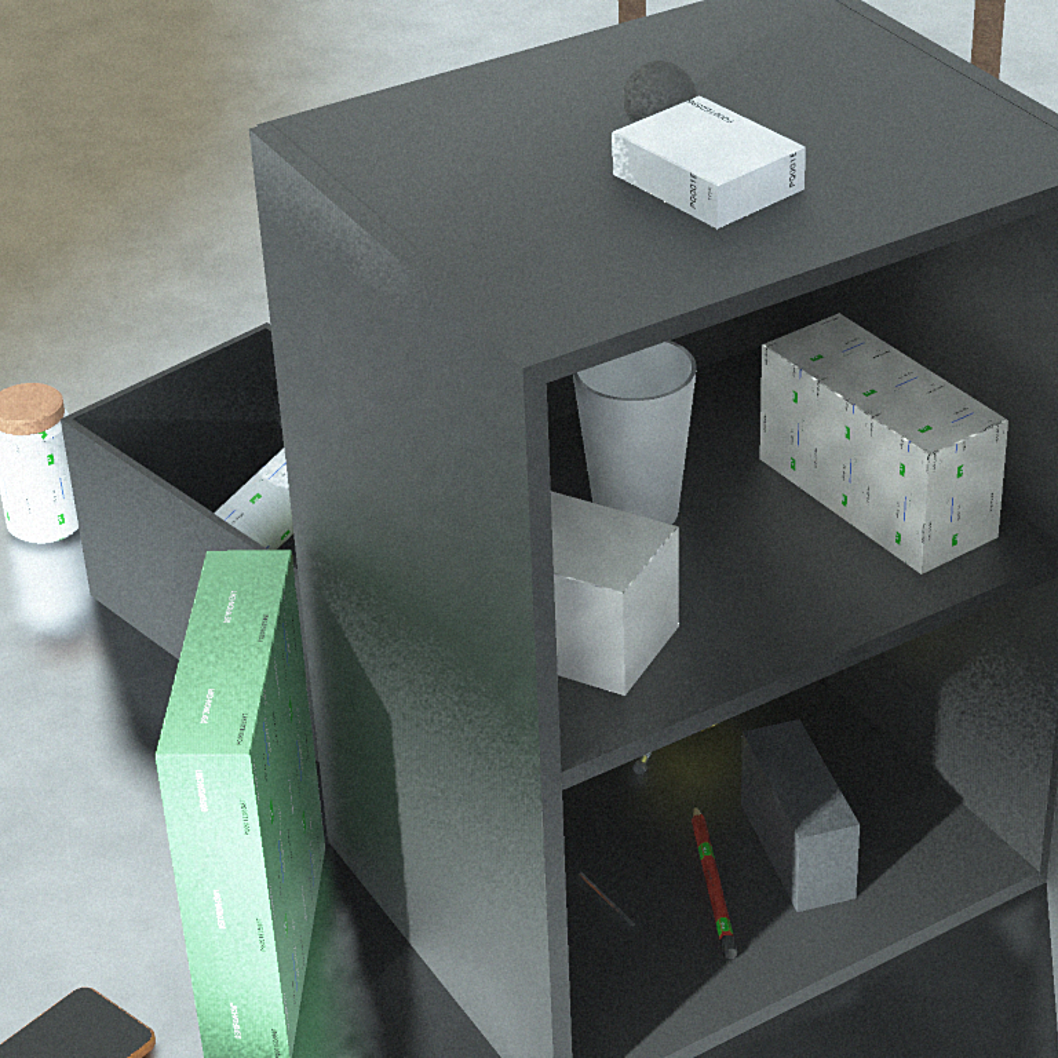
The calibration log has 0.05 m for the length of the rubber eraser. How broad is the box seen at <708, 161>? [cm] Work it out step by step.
Depth: about 142.0 cm
Endpoints: (633, 124), (782, 198)
Apparent size = sqrt((782 - 633)^2 + (198 - 124)^2) = 166 px
Focal length: about 2550 px
Actual size = depth * apparent size / focal length = 142.0 * 166 / 2550 = 9.2 cm
